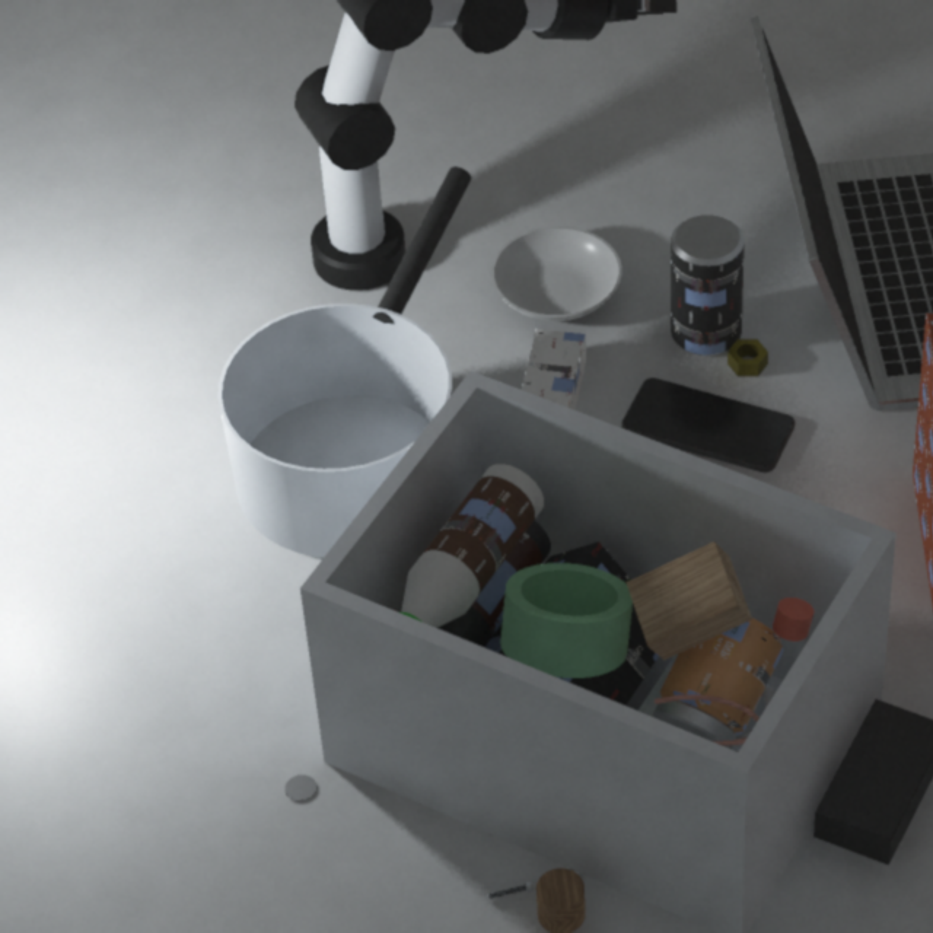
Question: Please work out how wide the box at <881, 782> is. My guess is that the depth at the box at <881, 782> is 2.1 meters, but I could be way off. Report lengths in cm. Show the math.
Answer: Depth ≈ 240.4 cm
Edge pixels: (842, 761), (920, 801)
Size in pixels = √((920 − 842)² + (801 − 761)²) = 88 px
Focal length ≈ 3010 px
Physical size = depth × size in pixels / focal length = 240.4 × 88 / 3010 = 7.0 cm
